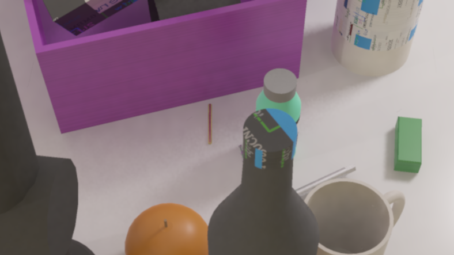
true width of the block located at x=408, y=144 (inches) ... 1
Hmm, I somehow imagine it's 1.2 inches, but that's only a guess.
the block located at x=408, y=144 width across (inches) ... 1
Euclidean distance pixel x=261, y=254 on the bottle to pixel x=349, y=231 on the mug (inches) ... 8.8
